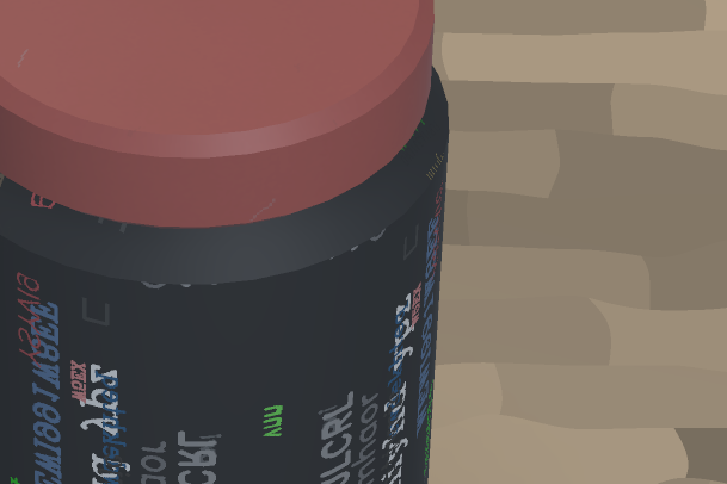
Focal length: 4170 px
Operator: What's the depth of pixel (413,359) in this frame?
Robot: roughly 54.9 centimeters
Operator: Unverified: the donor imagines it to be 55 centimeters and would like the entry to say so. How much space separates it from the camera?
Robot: roughly 54.9 centimeters
